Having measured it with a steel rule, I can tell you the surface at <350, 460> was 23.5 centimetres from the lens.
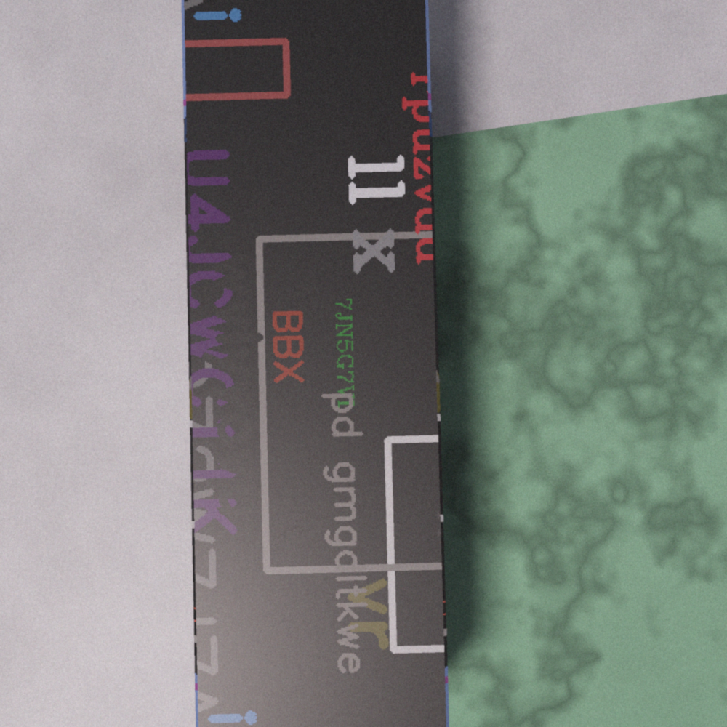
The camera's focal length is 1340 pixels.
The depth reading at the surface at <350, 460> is 23.5 centimetres.
